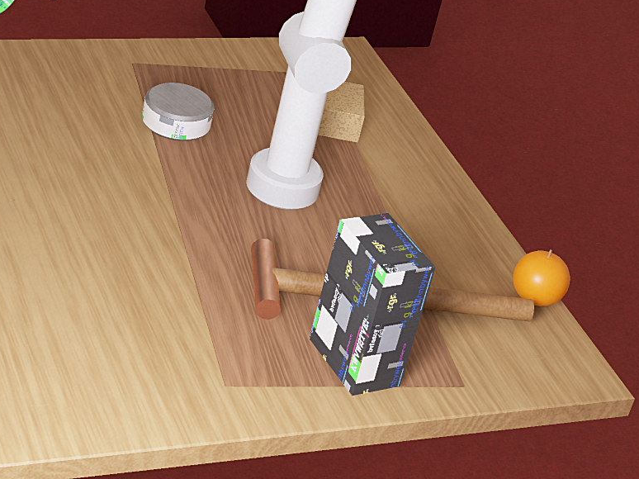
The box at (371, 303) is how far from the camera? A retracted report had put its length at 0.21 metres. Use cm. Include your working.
True span ≈ 18.1 cm
Endpoints: (349, 391), (393, 220)
Span in the image = √((393 − 349)² + (391 − 220)²) = 177 px
Focal length ≈ 1780 px
Depth = focal length × true span / span in the image = 1780 × 18.1 / 177 = 182.0 cm
